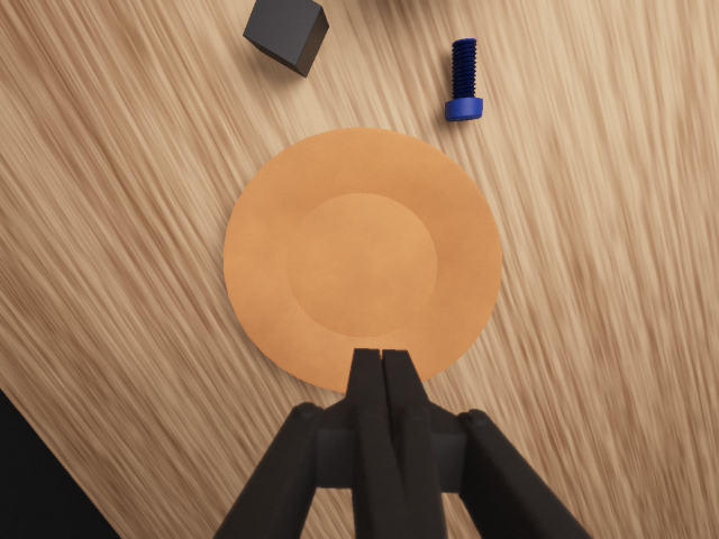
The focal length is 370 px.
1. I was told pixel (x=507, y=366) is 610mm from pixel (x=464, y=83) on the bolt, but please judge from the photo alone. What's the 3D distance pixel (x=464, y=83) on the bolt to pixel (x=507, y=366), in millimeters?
About 228mm
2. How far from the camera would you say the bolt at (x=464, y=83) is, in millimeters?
About 237mm
